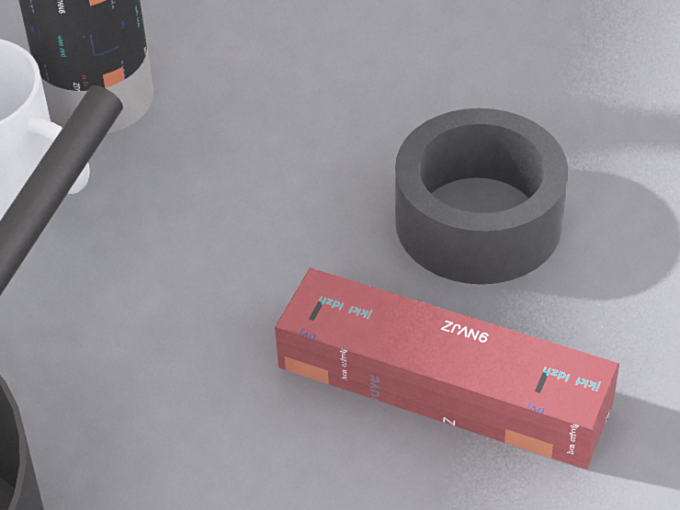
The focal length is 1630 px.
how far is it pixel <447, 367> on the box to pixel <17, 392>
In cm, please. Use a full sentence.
The 3D distance between pixel <447, 367> on the box and pixel <17, 392> comes to 25.1cm.

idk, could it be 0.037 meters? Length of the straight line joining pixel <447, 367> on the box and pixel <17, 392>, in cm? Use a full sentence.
From pixel <447, 367> on the box to pixel <17, 392> it is 25.1cm.

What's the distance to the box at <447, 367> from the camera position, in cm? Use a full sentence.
Seen from the camera, the box at <447, 367> lies at a depth of 89.7cm.

